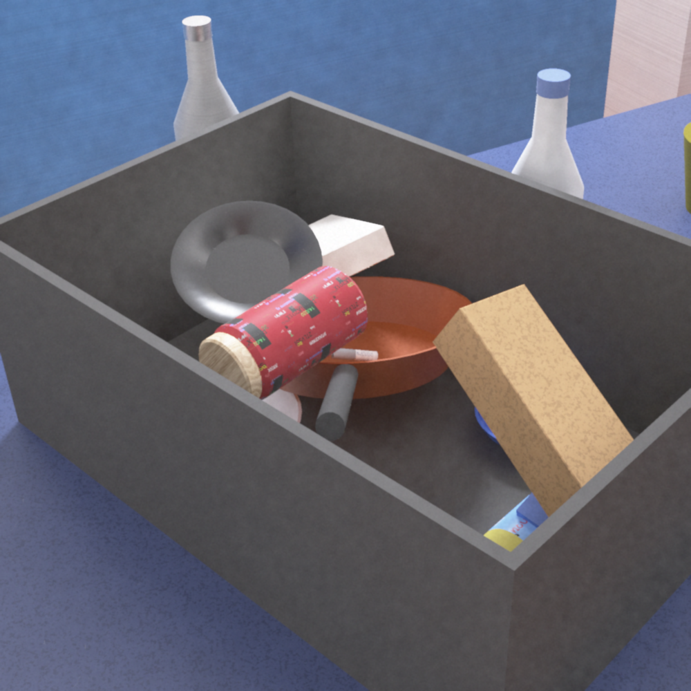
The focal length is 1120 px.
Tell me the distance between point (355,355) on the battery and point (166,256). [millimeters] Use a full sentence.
The distance from point (355,355) on the battery to point (166,256) is 244 mm.
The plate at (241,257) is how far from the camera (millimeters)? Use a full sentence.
Relative to the camera, the plate at (241,257) sits at a depth of 1055 mm.
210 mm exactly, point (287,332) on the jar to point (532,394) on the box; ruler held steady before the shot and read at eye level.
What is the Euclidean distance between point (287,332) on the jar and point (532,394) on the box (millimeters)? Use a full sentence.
The 3D distance between point (287,332) on the jar and point (532,394) on the box comes to 210 mm.
